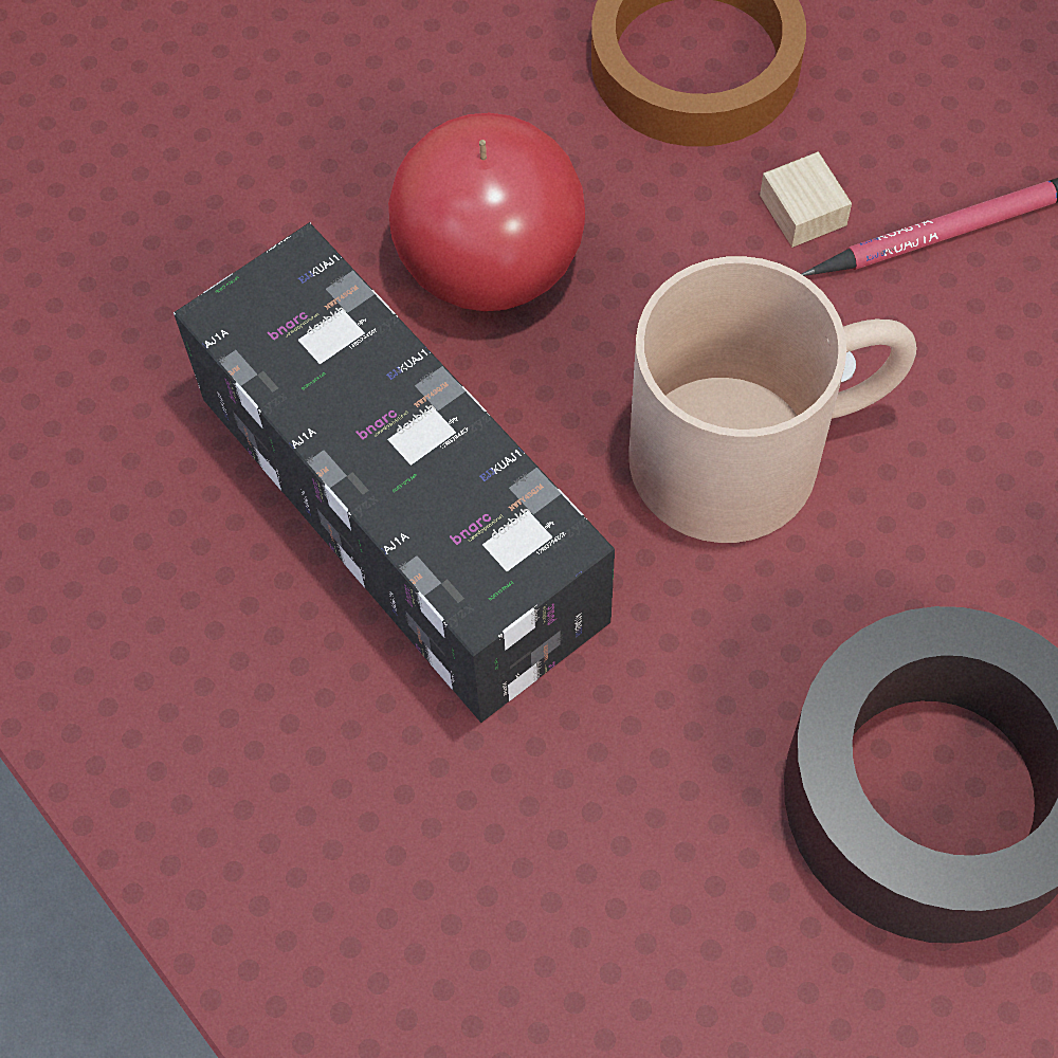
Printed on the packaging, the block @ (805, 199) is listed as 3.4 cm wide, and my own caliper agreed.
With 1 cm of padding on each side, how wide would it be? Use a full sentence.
That comes to 5.4 cm.
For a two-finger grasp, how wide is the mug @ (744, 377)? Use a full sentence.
The span of the mug @ (744, 377) from edge to edge is 10 cm.
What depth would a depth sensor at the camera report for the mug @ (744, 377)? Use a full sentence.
The camera sees the mug @ (744, 377) at a depth of 89.4 cm.
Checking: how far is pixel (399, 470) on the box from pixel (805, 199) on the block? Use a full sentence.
As the crow flies, pixel (399, 470) on the box to pixel (805, 199) on the block is 26.5 cm.
